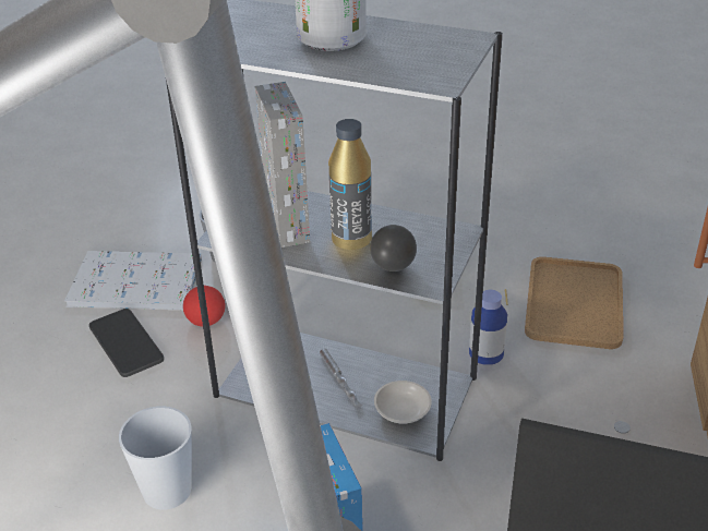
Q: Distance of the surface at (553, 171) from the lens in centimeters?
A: 187.6 cm.
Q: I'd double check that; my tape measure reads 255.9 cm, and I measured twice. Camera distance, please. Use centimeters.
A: 255.9 cm.
